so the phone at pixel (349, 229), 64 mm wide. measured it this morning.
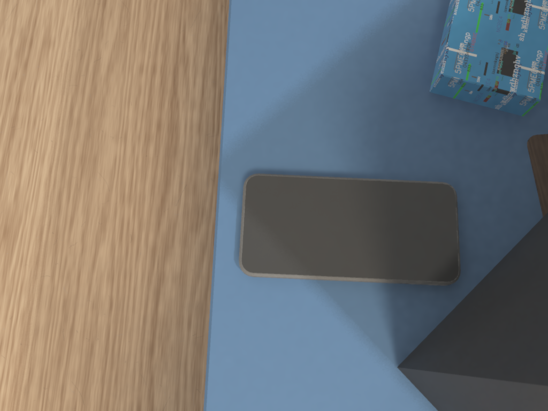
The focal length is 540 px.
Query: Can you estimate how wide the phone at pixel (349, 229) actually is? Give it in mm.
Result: 64 mm
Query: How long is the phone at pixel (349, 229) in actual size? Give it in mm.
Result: 131 mm
